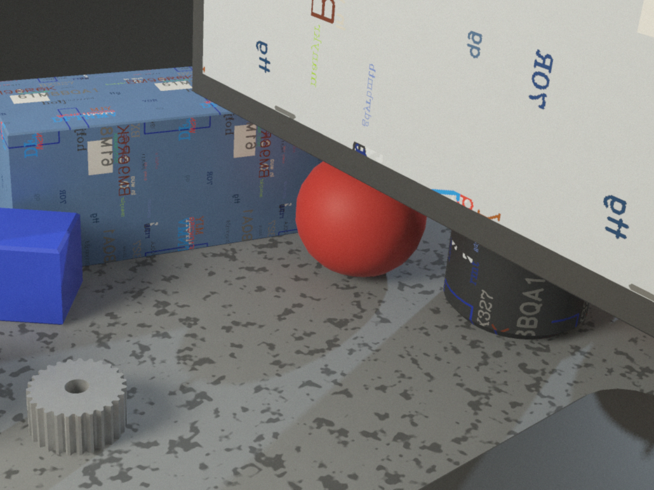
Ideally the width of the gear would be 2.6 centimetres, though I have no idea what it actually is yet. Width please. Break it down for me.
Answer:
Distance ≈ 37.4 cm
Edges: (27, 409), (126, 404)
Size in the image = √((126 − 27)² + (409 − 404)²) = 99 px
Focal length ≈ 1020 px
Real size = distance × size in the image ÷ focal length = 37.4 × 99 ÷ 1020 = 3.6 cm
